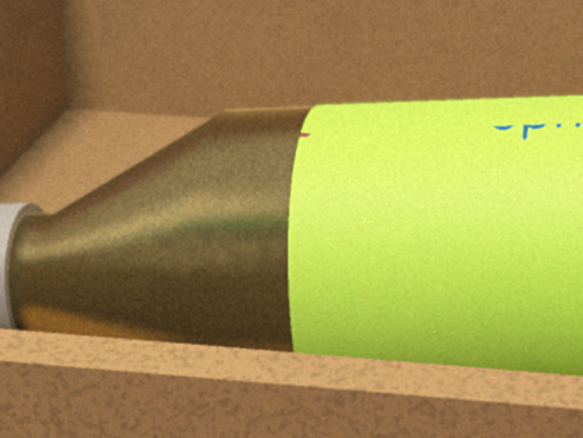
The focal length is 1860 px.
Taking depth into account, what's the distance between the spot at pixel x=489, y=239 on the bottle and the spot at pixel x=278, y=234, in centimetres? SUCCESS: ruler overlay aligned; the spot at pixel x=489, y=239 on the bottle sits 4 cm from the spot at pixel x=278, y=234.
4 cm
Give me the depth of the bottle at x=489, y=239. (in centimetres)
34.3 cm
